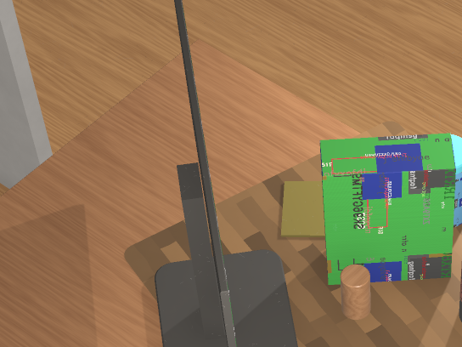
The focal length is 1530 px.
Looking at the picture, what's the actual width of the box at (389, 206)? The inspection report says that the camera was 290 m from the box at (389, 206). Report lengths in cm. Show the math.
290 m can't be right, so I'll go by the picture.
Distance: about 192.7 cm
Edge pixels: (323, 212), (453, 205)
Apparent span = sqrt((453 - 323)^2 + (212 - 205)^2) = 130 px
True span = distance * apparent span / focal length = 192.7 * 130 / 1530 = 16.4 cm
